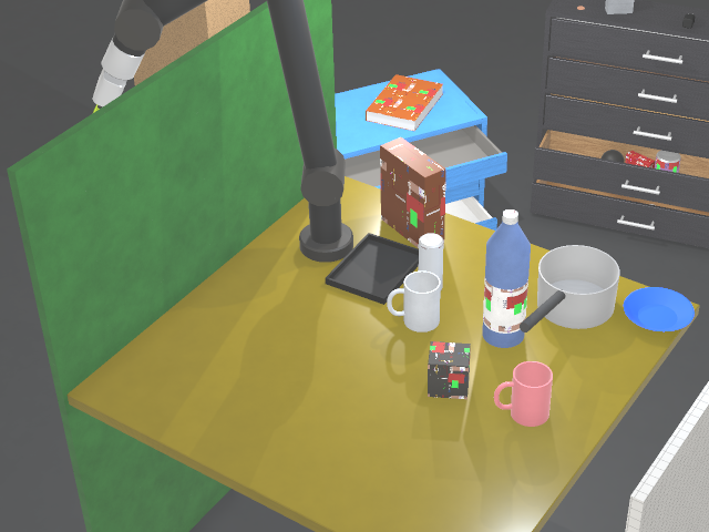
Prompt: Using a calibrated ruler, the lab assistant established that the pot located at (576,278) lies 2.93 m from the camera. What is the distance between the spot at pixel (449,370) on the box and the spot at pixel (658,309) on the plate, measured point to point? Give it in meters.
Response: ~0.53 m

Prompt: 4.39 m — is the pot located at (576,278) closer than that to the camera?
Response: yes

